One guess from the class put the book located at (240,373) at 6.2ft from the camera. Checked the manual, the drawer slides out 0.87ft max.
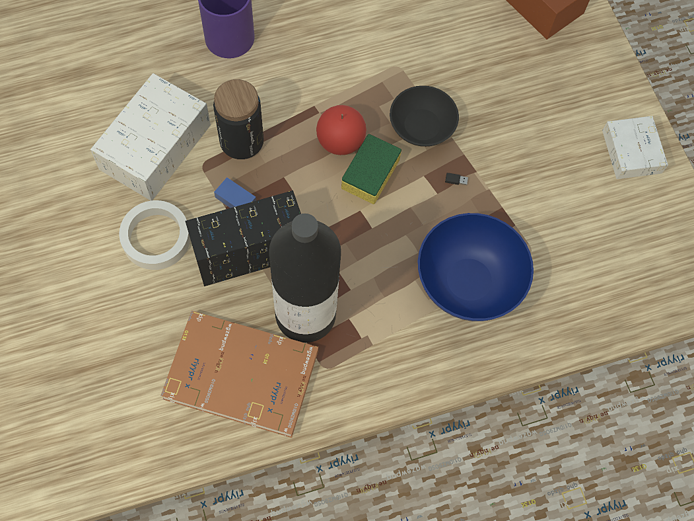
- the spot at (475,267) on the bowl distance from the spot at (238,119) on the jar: 1.3ft.
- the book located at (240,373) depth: 4.3ft.
